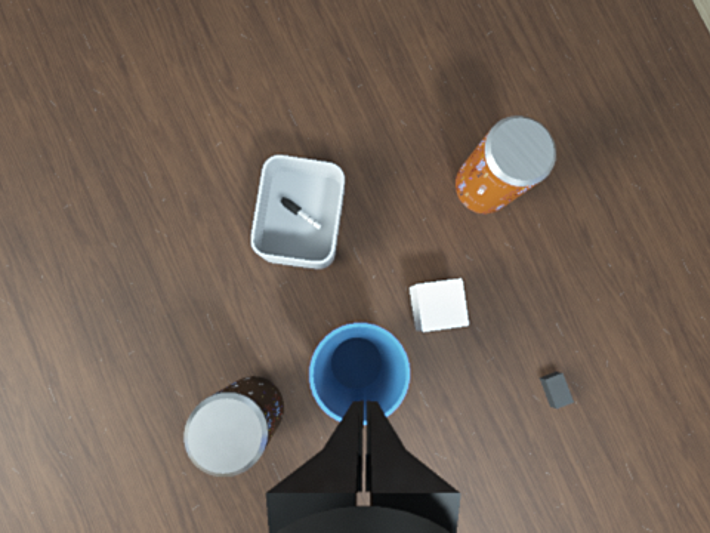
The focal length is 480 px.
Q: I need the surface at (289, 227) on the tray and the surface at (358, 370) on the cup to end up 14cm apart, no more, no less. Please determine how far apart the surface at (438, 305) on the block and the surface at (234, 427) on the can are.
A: ~22.1cm.
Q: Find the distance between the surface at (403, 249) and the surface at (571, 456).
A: ~29.2cm.
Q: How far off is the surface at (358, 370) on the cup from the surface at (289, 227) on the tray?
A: ~17.3cm.
